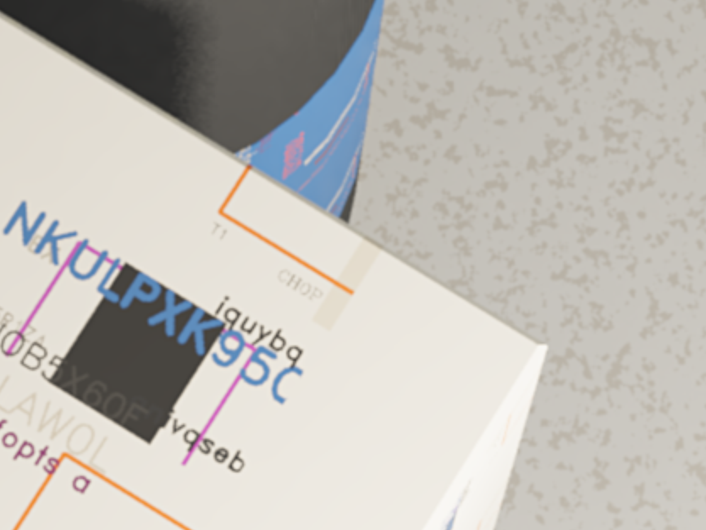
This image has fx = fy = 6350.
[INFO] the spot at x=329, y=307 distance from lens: 772 millimeters
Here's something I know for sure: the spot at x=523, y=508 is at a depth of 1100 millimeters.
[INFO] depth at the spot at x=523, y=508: 1100 millimeters
